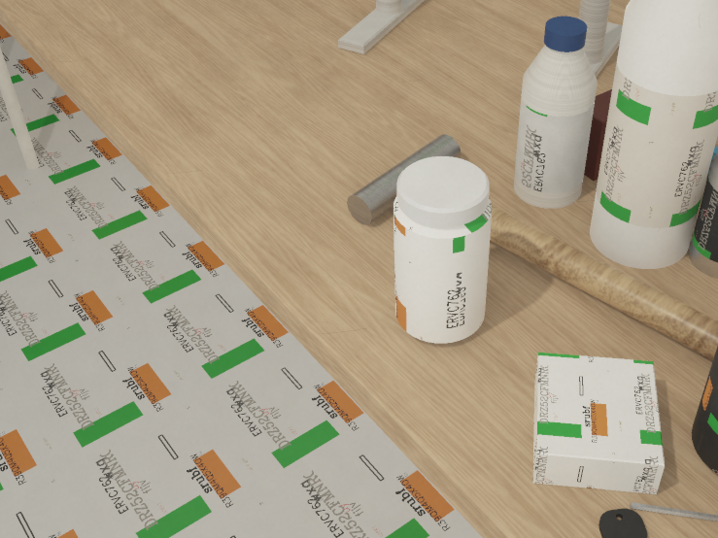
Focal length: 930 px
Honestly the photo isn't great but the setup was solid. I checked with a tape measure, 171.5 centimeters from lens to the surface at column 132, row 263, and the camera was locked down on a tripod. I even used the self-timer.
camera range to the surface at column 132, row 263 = 171.5 centimeters.
